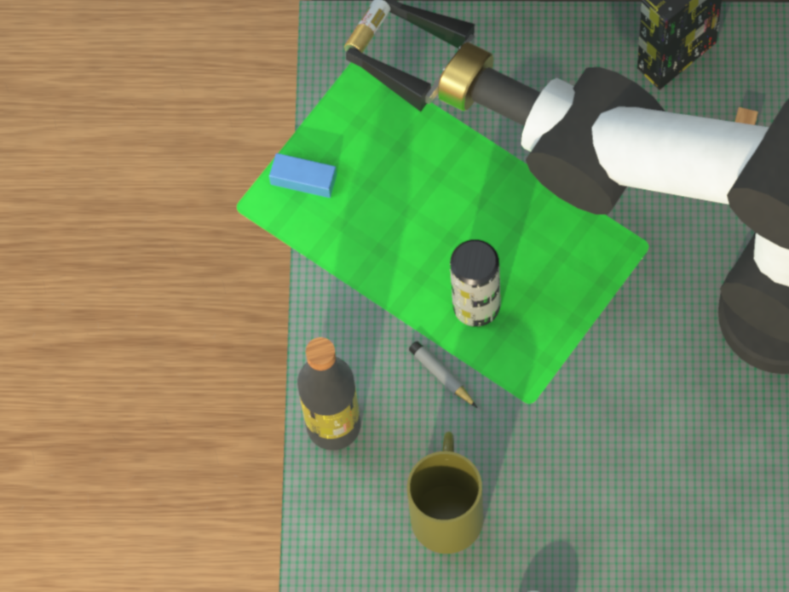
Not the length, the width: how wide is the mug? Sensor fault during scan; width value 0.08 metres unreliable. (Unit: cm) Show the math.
Distance ≈ 338.1 cm
Opposite edges: (407, 494), (481, 490)
Apparent span = √((481 − 407)² + (494 − 490)²) = 74 px
Focal length ≈ 3150 px
Actual span = distance × apparent span / focal length = 338.1 × 74 / 3150 = 7.9 cm
